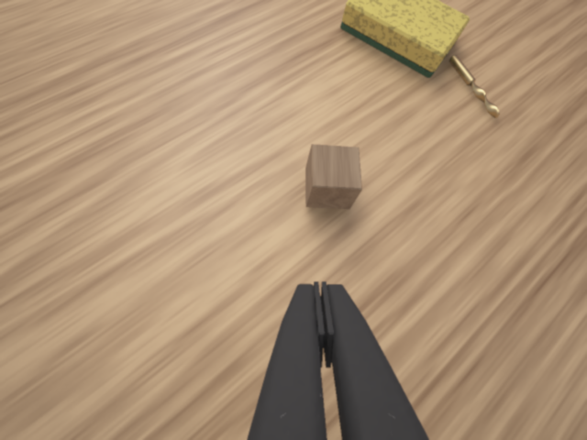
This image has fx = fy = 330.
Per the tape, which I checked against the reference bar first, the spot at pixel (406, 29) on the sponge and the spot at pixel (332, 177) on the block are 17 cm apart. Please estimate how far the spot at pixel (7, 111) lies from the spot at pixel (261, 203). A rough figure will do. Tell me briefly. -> 20 cm
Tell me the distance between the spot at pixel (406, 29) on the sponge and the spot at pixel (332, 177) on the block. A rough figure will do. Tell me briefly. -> I get 17 cm.
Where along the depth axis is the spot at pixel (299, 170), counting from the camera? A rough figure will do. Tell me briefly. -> It's 25 cm away.
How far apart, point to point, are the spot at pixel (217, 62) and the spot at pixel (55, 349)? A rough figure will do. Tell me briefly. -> I get 24 cm.
